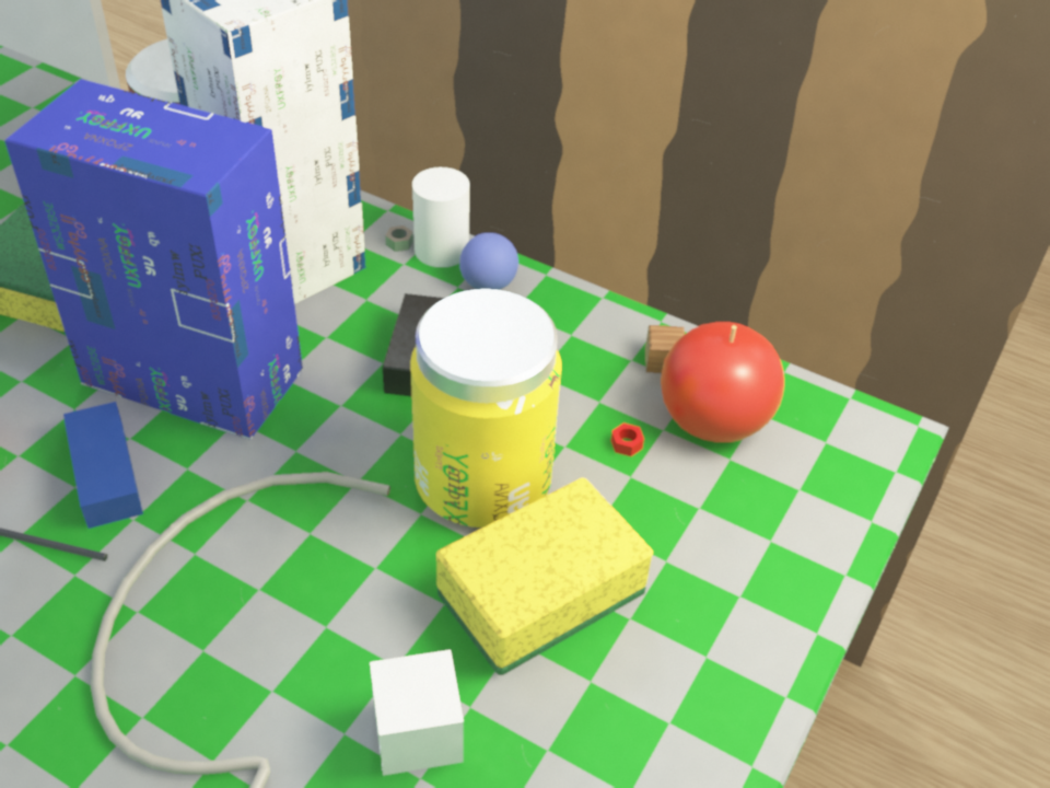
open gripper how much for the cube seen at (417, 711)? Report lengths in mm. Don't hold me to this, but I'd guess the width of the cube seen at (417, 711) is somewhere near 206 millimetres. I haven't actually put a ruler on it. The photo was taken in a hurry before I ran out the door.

36

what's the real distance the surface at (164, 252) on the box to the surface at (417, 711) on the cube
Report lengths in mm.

253

